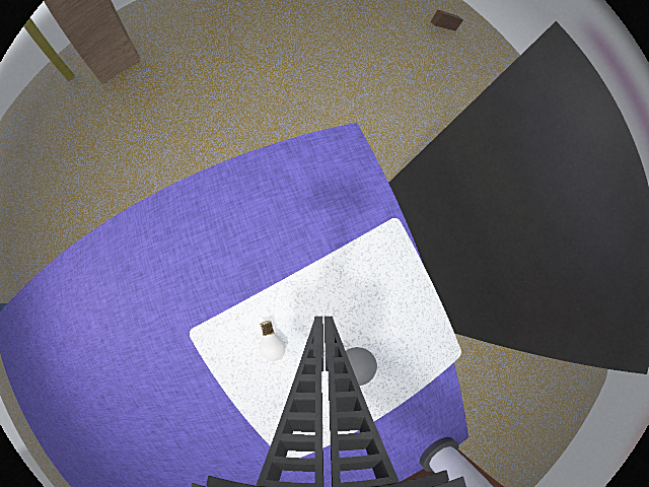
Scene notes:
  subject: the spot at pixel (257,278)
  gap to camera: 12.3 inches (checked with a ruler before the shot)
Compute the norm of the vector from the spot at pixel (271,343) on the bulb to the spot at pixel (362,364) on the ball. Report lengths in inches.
4.7 inches

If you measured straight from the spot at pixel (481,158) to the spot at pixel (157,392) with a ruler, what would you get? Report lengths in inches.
33.8 inches

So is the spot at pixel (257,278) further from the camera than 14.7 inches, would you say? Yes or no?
no

